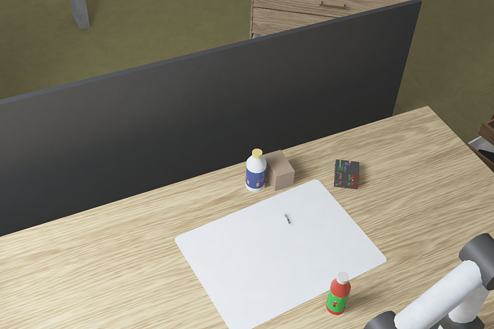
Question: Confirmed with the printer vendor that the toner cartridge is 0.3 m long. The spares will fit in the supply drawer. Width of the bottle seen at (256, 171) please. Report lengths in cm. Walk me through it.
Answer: Depth ≈ 195.3 cm
Edges: (246, 169), (265, 171)
Size in pixels = sqrt((265 - 246)^2 + (171 - 169)^2) = 19 px
Focal length ≈ 650 px
Physical size = depth * size in pixels / focal length = 195.3 * 19 / 650 = 5.7 cm
